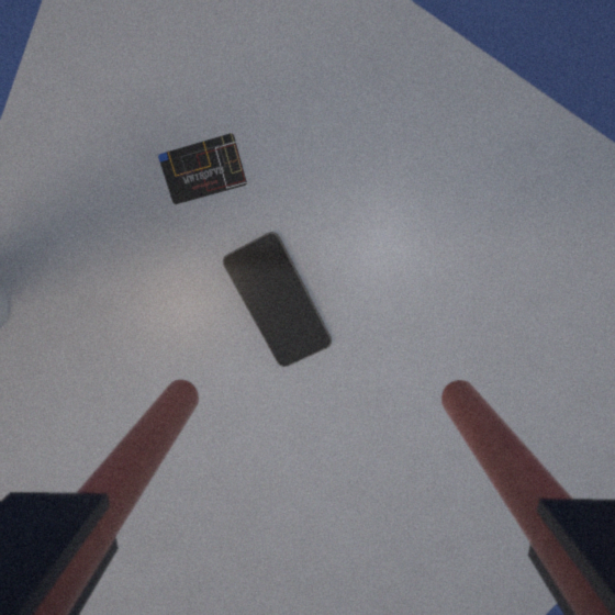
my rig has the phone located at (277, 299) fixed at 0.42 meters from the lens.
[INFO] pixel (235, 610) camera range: 0.54 meters
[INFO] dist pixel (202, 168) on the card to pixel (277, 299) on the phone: 0.17 meters
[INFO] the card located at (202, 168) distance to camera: 0.4 meters
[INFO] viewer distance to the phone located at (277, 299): 0.42 meters
